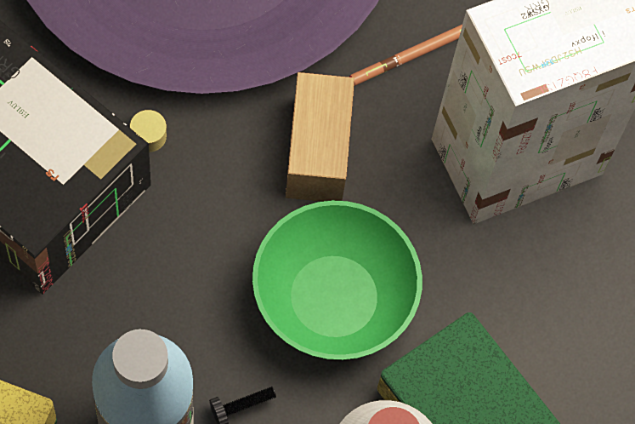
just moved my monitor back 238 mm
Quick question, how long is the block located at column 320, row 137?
around 80 mm
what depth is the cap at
around 1224 mm
